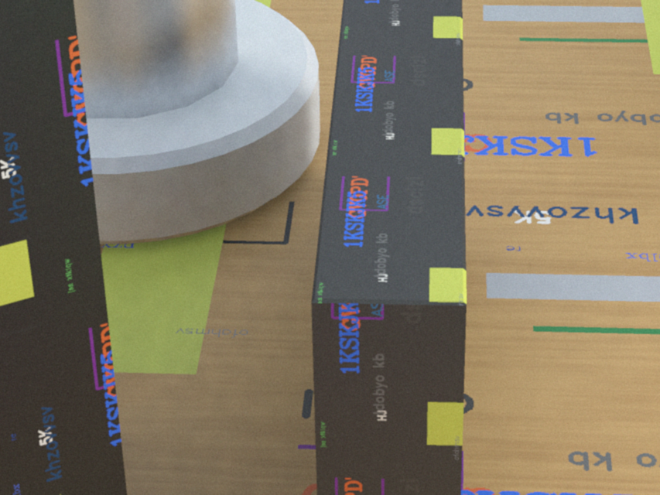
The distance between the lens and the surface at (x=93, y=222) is 0.431 m.
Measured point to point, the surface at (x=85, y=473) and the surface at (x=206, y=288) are 0.145 m apart.
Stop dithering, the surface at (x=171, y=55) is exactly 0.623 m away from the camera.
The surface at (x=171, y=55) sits 0.623 m from the camera.
